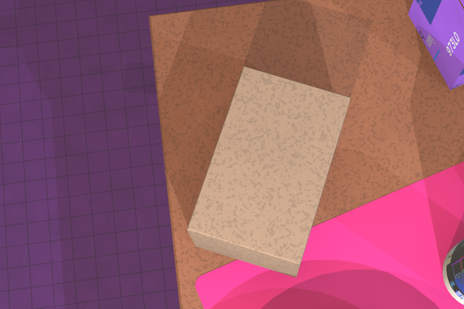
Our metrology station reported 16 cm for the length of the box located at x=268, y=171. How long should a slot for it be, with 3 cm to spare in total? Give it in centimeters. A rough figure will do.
That would be 19 cm.
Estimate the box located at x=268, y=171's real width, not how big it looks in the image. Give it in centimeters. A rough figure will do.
9 cm wide.
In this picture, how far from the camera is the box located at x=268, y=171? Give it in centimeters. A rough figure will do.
Depth: 64 cm.
